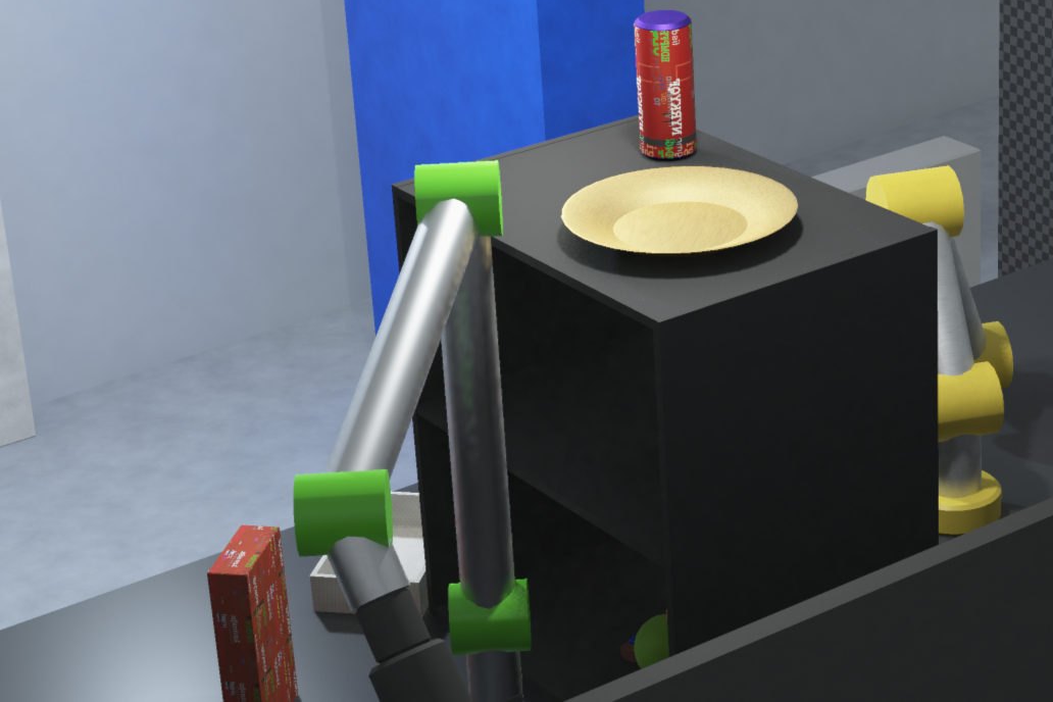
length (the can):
14 cm
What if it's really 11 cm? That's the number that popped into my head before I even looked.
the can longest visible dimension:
14 cm
